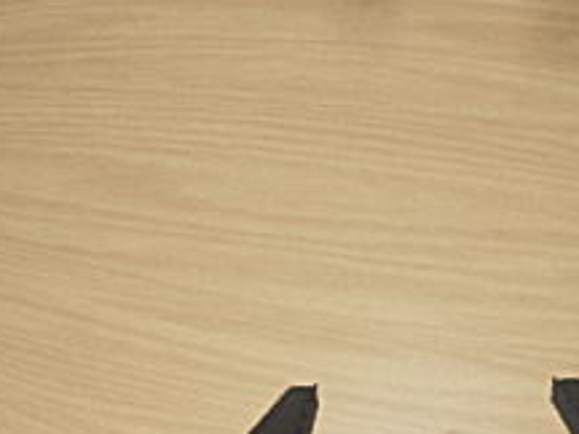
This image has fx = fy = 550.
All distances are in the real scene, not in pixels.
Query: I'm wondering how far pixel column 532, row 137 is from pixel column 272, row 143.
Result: About 0.089 m.
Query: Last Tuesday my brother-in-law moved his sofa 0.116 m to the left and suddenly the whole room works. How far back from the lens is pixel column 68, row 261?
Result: About 0.229 m from the camera.
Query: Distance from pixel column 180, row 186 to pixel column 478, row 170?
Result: Somewhere around 0.109 m.
